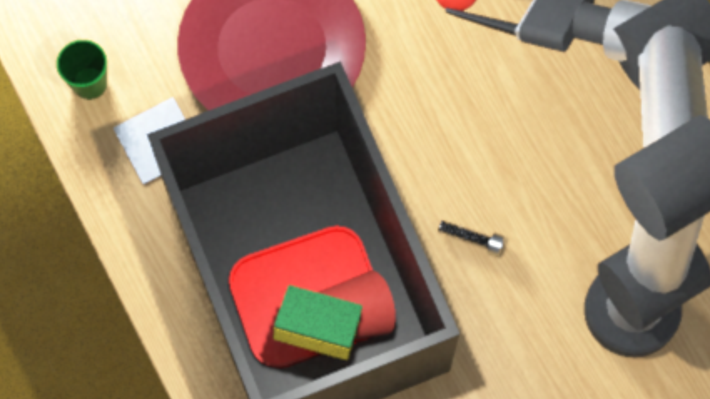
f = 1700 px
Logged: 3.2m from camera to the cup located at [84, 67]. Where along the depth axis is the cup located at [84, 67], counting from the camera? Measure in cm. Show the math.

Depth = 320.0 cm, as given
Answer: 320.0 cm
